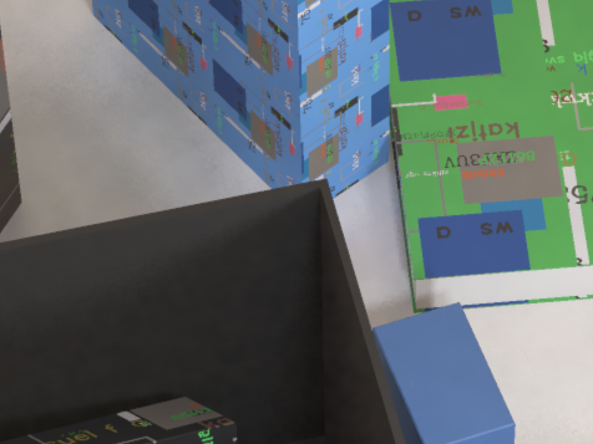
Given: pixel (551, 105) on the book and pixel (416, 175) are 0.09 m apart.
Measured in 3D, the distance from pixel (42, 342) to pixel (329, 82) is 0.24 m.
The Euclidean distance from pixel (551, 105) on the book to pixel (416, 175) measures 0.09 m.
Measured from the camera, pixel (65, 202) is 2.29 m away.
